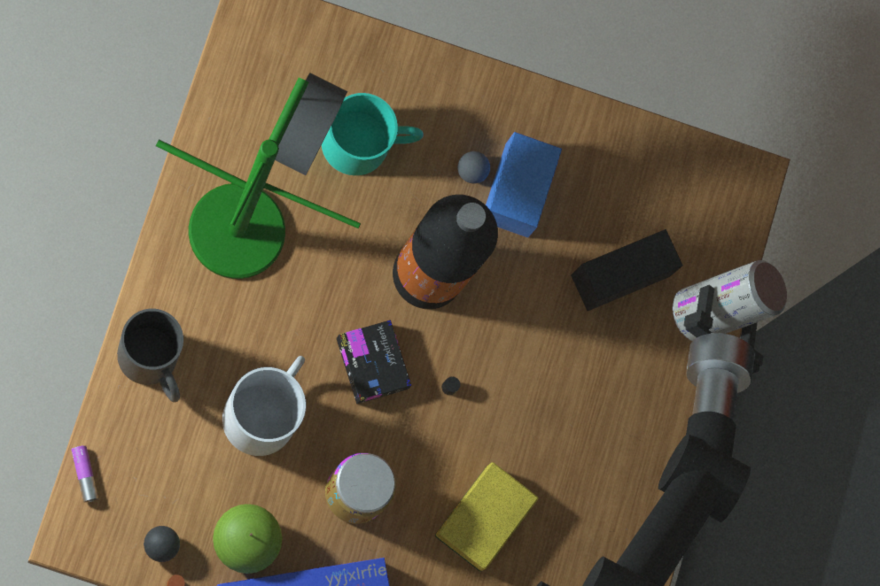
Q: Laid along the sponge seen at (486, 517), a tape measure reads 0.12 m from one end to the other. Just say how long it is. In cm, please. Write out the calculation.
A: Real size = 12.0 cm (as stated)
No estimate is needed, so the answer is 12.0 cm.
